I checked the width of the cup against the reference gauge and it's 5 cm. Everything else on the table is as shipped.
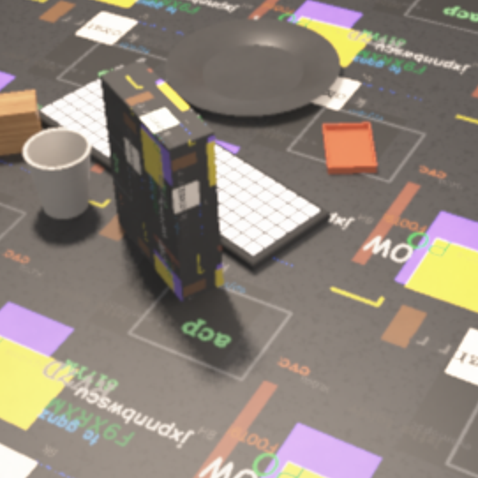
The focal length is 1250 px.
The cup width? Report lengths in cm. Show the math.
Real size = 5.0 cm (as stated)
Answer: 5.0 cm
